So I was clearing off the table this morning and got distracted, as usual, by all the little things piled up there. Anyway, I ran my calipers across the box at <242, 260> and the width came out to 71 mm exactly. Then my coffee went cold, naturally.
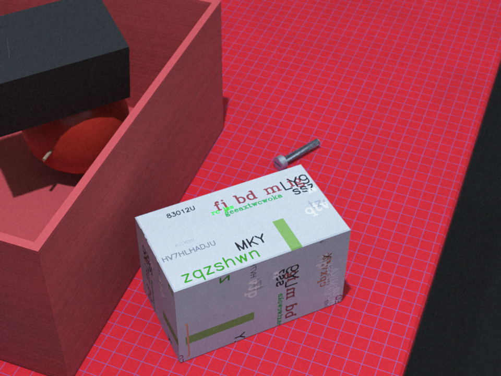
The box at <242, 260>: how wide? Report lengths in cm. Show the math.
True size ≈ 7.1 cm, as given
No estimate is needed, so the answer is 7.1 cm.
